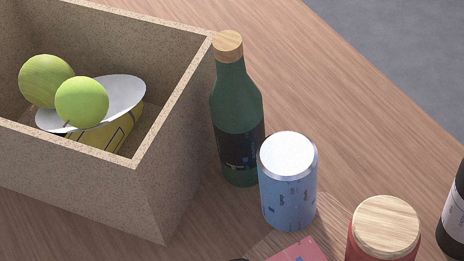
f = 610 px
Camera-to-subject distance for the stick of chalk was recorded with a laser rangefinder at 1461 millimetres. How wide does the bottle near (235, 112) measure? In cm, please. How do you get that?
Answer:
Distance ≈ 66.7 cm
Edges: (210, 113), (262, 103)
Apparent size = √((262 - 210)² + (113 - 103)²) = 53 px
True size = distance × apparent size / focal length = 66.7 × 53 / 610 = 5.8 cm
